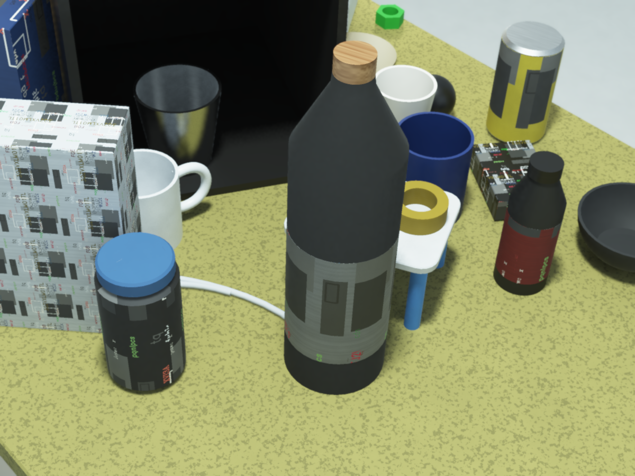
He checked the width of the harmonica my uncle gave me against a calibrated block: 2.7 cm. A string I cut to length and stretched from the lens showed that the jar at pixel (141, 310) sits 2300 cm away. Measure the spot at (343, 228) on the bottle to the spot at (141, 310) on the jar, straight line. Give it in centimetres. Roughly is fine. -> Around 18 cm.
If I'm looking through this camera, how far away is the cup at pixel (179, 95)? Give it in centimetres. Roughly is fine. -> The cup at pixel (179, 95) sits about 108 cm away.
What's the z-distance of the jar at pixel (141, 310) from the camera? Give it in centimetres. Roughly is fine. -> That 2300 cm doesn't fit this picture. I'd estimate 80 cm.
